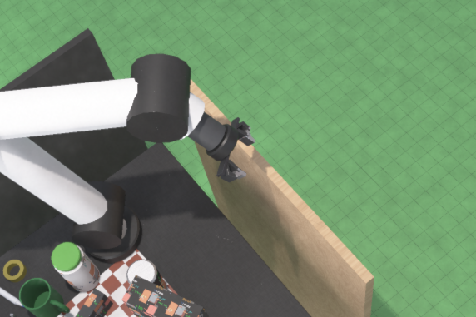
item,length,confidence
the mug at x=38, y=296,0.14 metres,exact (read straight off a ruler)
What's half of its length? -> That would be 0.07 metres.
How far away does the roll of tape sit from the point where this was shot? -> The z-distance from the camera to the roll of tape is 2.46 metres.
